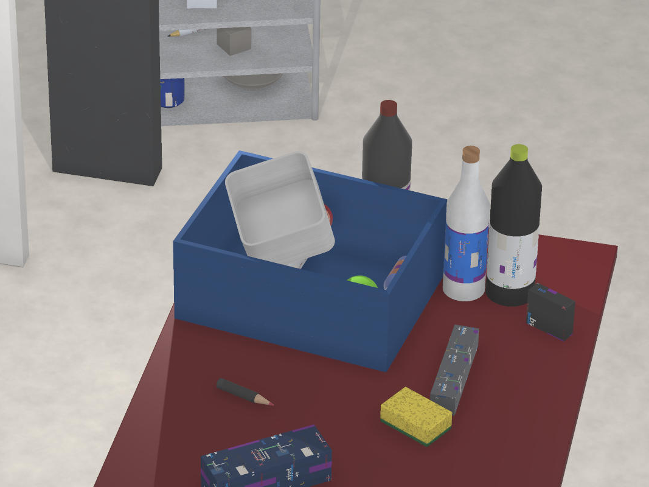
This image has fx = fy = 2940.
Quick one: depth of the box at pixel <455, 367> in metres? 5.04 m
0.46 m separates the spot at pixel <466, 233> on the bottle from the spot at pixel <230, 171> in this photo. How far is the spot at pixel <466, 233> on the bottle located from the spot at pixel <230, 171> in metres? 0.46 m
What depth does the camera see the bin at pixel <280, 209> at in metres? 5.35 m
